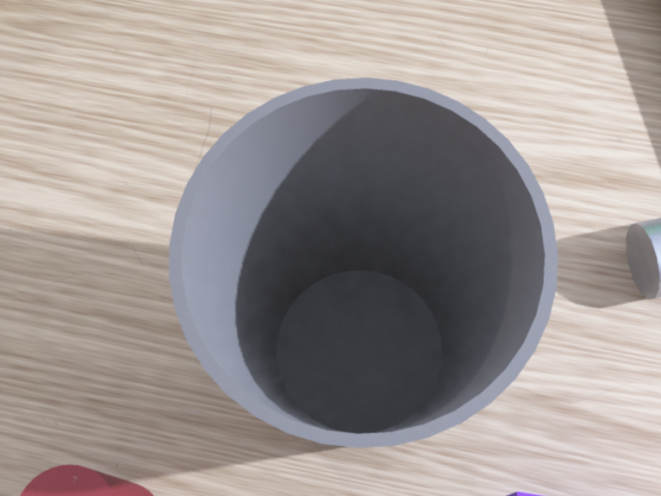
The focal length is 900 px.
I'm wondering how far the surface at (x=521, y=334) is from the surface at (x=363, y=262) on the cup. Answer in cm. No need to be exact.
11
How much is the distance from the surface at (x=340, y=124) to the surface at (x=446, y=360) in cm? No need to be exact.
10
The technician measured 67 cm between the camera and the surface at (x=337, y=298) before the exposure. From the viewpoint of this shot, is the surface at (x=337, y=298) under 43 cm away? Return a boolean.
False
